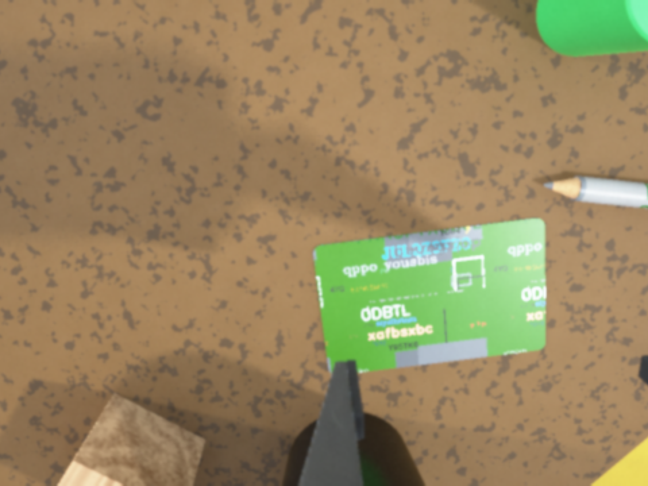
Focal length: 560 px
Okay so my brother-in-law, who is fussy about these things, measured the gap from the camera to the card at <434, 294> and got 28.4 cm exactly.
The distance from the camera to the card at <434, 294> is 28.4 cm.
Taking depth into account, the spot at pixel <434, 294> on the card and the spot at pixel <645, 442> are 15.5 cm apart.
